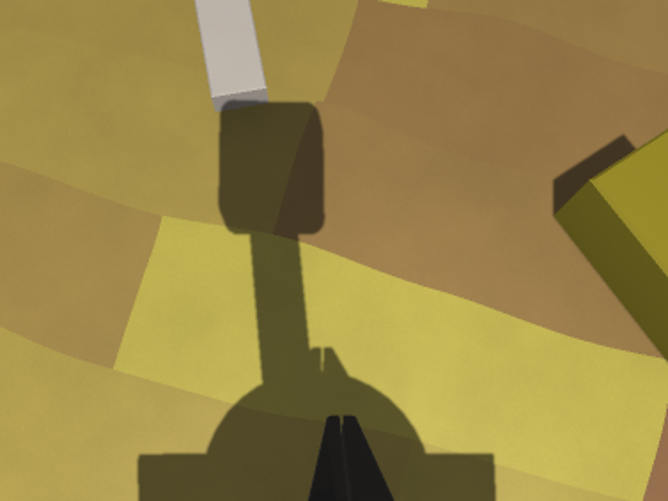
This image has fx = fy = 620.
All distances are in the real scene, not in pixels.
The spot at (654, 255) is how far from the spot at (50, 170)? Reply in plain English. Somewhere around 8.5 inches.
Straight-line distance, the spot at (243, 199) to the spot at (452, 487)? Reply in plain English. Approximately 5.1 inches.
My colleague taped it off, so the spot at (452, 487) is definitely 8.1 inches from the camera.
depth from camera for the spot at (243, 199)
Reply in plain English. 9.3 inches from the camera.
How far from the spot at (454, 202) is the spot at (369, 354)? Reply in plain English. Straight line: 2.6 inches.
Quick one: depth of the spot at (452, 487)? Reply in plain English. The depth is 8.1 inches.
